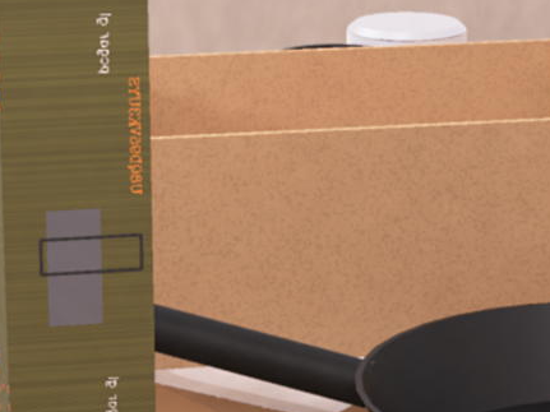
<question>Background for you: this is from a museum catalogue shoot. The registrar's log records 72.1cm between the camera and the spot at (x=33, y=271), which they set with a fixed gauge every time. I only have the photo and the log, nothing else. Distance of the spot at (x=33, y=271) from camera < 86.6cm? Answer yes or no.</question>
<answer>yes</answer>
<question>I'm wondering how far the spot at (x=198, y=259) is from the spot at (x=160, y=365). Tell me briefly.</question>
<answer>Straight-line distance, the spot at (x=160, y=365) to the spot at (x=198, y=259): 4.4cm.</answer>
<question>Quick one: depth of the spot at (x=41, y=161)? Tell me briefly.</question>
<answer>Measured from the camera, the spot at (x=41, y=161) is 71.3cm away.</answer>
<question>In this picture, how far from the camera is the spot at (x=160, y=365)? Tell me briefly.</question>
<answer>Measured from the camera, the spot at (x=160, y=365) is 97.8cm away.</answer>
